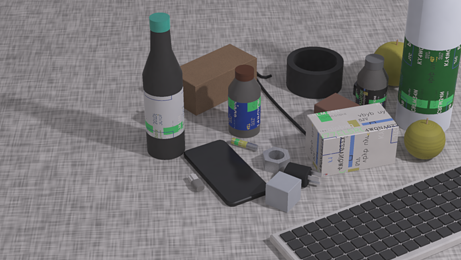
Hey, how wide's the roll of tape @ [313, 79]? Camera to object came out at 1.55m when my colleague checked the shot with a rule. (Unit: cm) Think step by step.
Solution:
Depth = 155.0 cm (from the question)
Opposite edges: (286, 71), (342, 73)
Apparent span = √((342 − 286)² + (73 − 71)²) = 56 px
Focal length ≈ 910 px
Physical span = depth × apparent span / focal length = 155.0 × 56 / 910 = 9.5 cm
